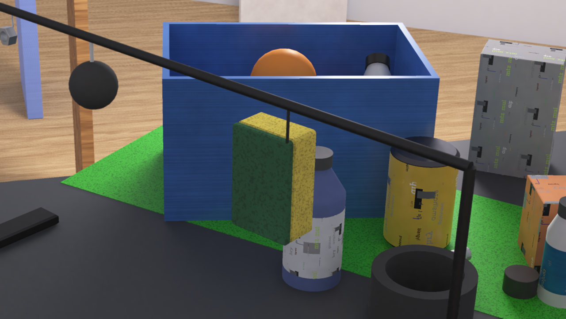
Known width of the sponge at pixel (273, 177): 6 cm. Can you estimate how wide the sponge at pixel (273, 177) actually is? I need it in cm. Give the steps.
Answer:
Real size = 6.0 cm (given)
So the width is 6.0 cm.
